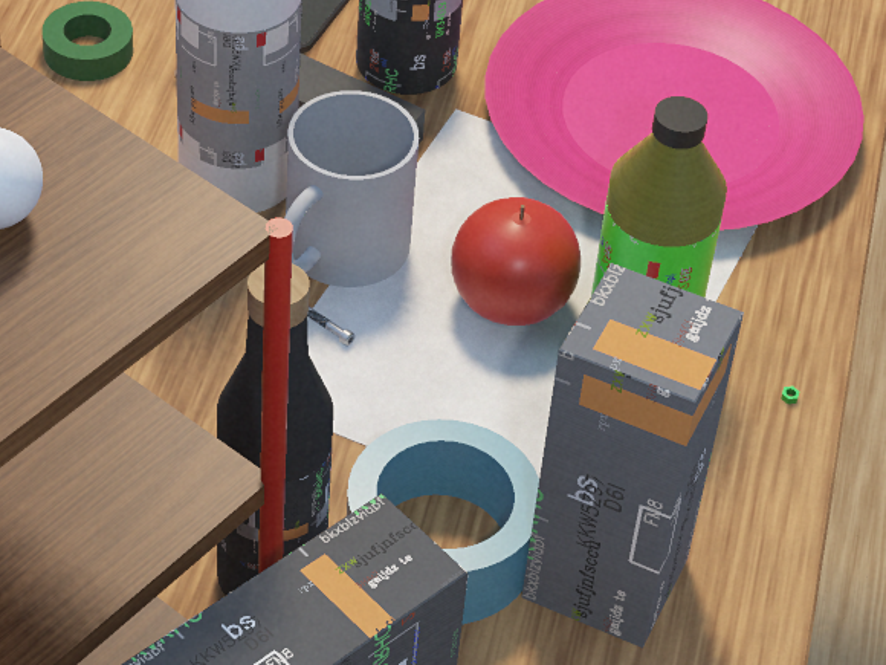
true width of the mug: 0.08 m
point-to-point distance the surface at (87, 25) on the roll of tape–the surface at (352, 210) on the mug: 0.3 m
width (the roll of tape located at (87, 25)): 0.06 m
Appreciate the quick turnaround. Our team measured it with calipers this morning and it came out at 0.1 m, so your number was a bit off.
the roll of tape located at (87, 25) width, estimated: 0.1 m
